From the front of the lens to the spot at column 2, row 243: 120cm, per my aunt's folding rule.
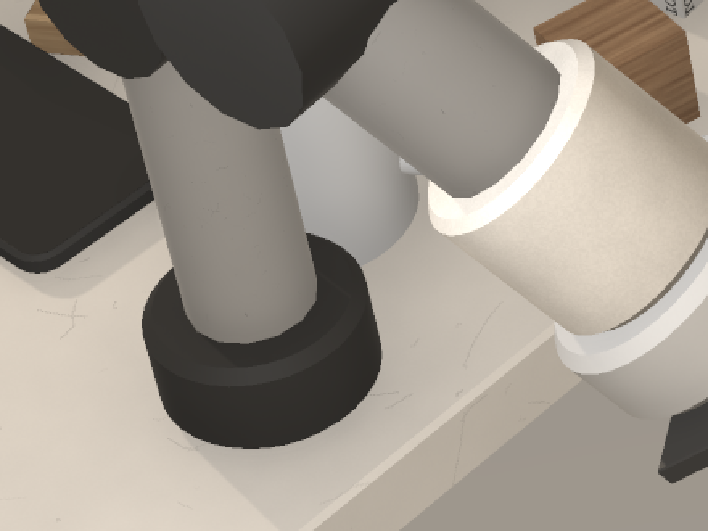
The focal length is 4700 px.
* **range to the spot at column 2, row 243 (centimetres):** 120
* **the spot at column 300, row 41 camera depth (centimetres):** 87
